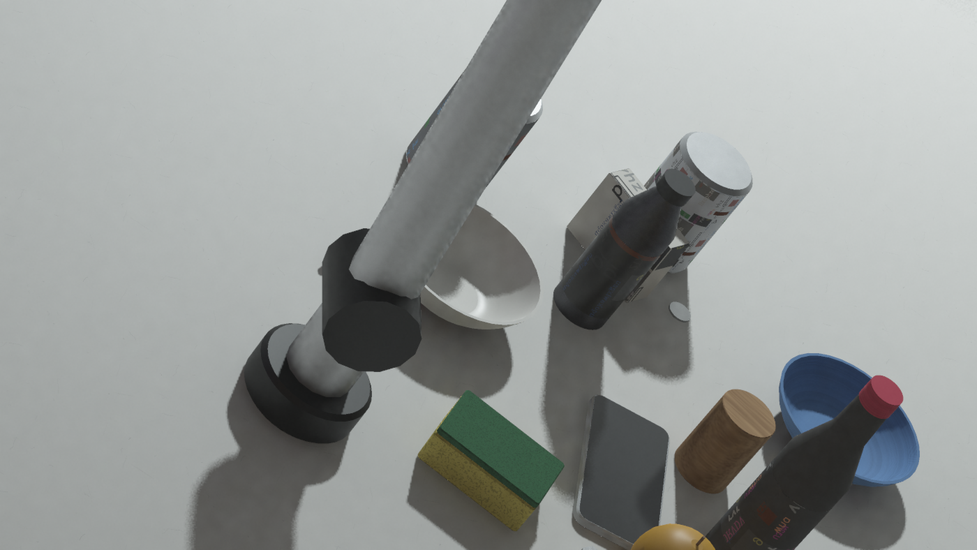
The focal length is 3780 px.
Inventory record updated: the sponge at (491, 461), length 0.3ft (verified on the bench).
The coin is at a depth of 9.9ft.
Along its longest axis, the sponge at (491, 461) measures 0.3ft.
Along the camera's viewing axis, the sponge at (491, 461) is 8.9ft out.
